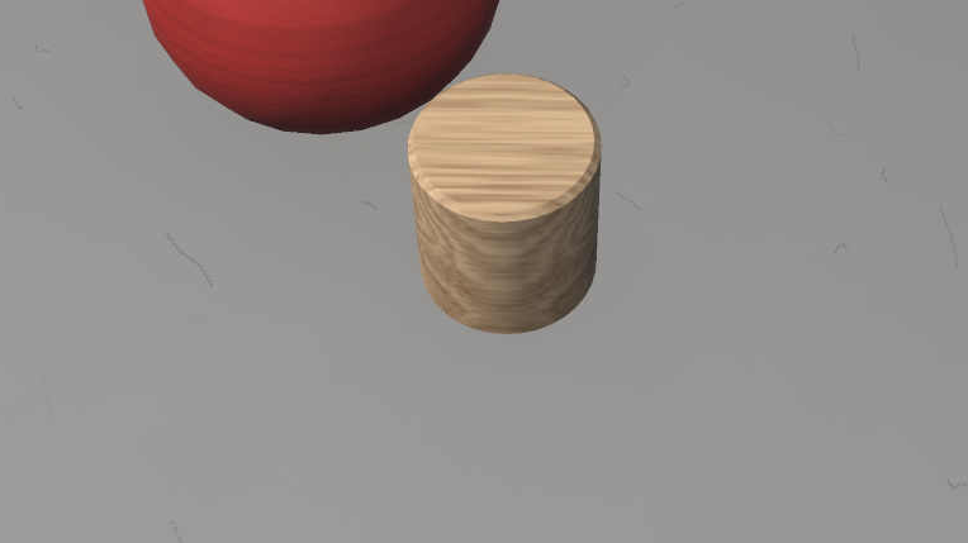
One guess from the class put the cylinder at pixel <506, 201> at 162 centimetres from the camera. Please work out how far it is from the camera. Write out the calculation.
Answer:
True size ~ 4.6 cm
Opposite edges: (504, 74), (504, 333)
Size in pixels = 333 - 74 = 259 px
Focal length ~ 1430 px
Depth = focal length * true size / size in pixels = 1430 * 4.6 / 259 = 25.4 cm
